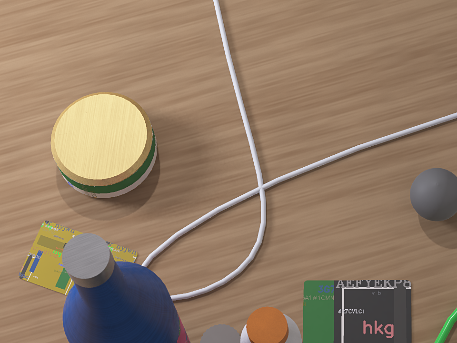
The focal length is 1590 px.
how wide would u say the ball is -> Approximately 0.042 m.
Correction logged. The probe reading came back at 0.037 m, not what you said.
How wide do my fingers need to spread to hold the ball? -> 0.037 m.
